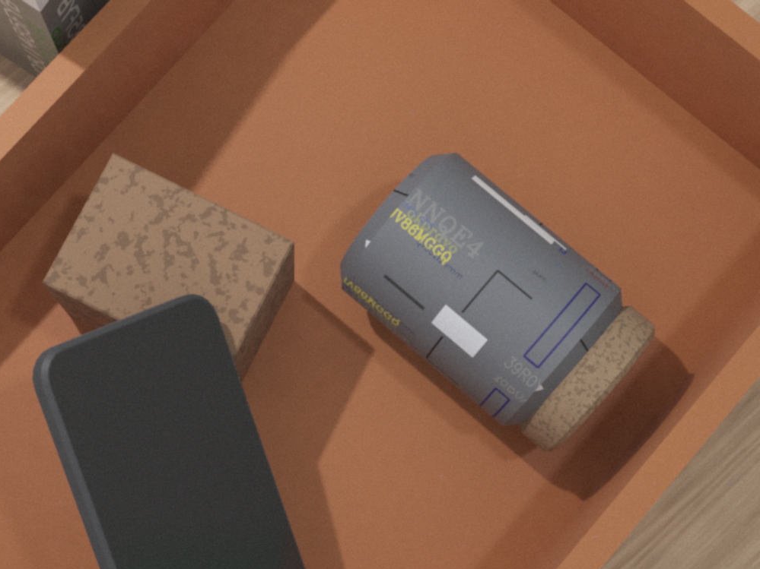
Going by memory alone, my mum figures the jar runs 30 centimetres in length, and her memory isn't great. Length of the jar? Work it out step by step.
Depth ≈ 51.2 cm
Endpoints: (381, 204), (607, 395)
Size in the image = sqrt((607 - 381)^2 + (395 - 204)^2) = 296 px
Focal length ≈ 1450 px
True size = depth * size in the image / focal length = 51.2 * 296 / 1450 = 10.5 cm
